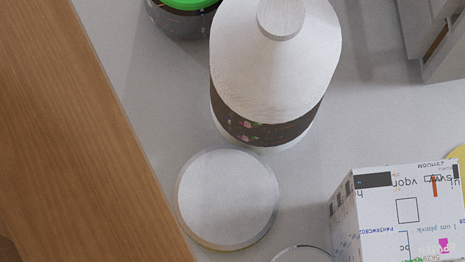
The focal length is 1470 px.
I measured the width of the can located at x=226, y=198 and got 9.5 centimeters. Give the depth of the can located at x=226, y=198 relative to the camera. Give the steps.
True span ≈ 9.5 cm (as stated)
Edges: (173, 198), (279, 198)
Span in pixels = 279 - 173 = 106 px
Distance from the camera = focal length · true span / span in pixels = 1470 · 9.5 / 106 = 131.7 cm
